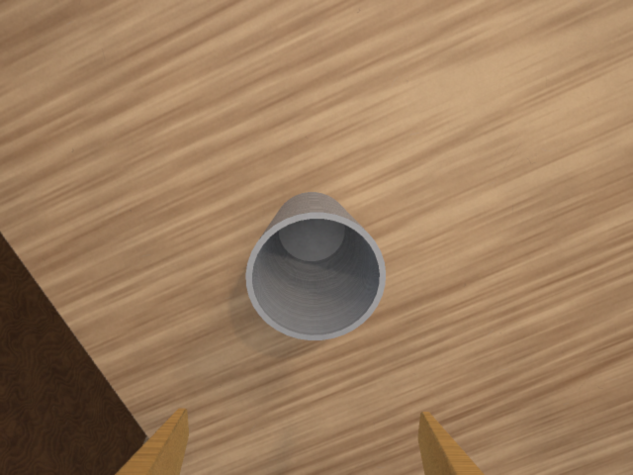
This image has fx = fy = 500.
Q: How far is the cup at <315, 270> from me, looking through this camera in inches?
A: 12 inches
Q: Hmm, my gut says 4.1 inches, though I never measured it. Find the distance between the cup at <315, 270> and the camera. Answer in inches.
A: 12 inches
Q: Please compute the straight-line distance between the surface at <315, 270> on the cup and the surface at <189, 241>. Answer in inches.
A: 3.2 inches
